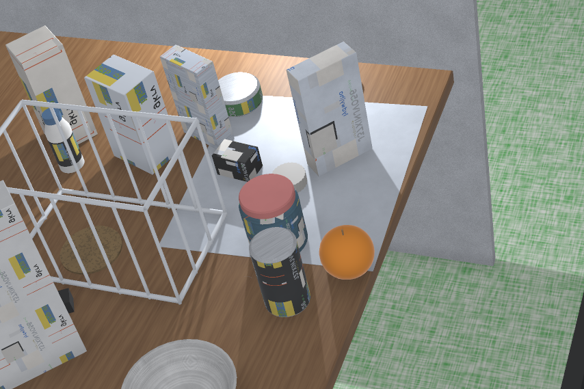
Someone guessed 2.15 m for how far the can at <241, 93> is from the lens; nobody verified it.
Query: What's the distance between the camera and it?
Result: 1.91 m.
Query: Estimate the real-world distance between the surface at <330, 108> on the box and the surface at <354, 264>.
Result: 0.27 m.
